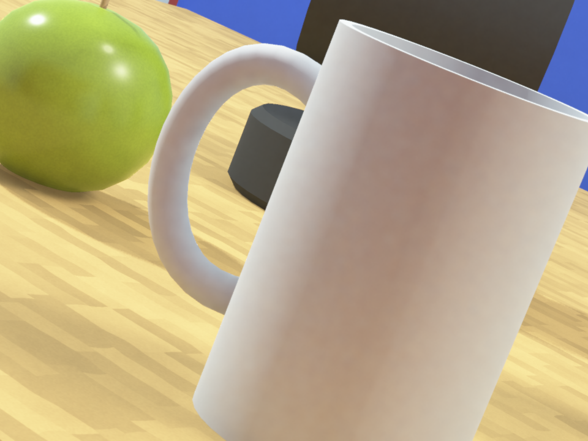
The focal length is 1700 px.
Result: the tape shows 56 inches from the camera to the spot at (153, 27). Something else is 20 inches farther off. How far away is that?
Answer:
76 inches
